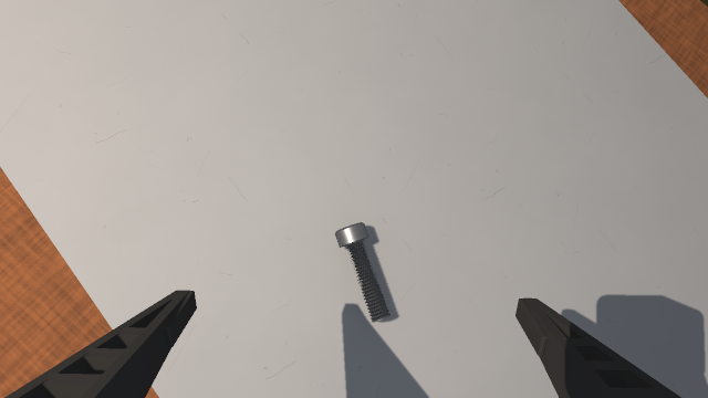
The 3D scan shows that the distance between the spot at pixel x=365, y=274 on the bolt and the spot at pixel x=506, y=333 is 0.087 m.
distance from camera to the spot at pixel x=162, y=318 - 0.099 m
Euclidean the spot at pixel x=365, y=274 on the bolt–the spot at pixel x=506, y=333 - 0.087 m
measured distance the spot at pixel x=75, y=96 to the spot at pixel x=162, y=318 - 0.179 m
